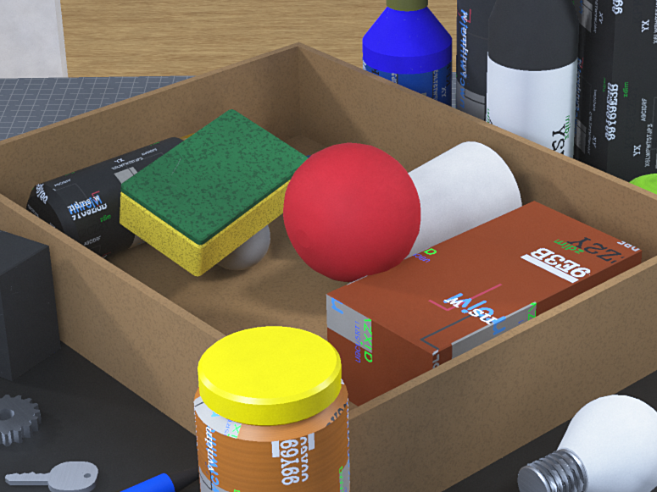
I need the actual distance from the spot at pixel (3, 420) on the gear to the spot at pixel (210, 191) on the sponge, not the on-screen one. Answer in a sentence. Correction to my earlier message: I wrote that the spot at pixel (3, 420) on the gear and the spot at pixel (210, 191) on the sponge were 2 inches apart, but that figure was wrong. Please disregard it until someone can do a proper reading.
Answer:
Measured in 3D, the distance from the spot at pixel (3, 420) on the gear to the spot at pixel (210, 191) on the sponge is 7.7 inches.
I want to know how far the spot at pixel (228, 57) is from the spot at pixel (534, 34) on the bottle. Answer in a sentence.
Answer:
Going straight from the spot at pixel (534, 34) on the bottle to the spot at pixel (228, 57) covers 96.2 inches.
